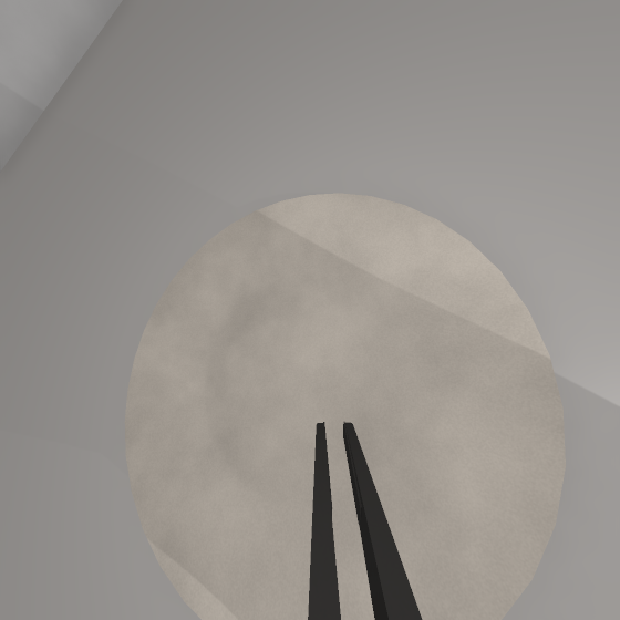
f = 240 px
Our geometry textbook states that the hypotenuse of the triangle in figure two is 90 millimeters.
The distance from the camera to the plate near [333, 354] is 124 millimeters.
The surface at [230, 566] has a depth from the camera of 105 millimeters.
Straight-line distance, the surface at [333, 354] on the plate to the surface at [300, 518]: 75 millimeters.
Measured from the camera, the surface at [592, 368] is 96 millimeters away.
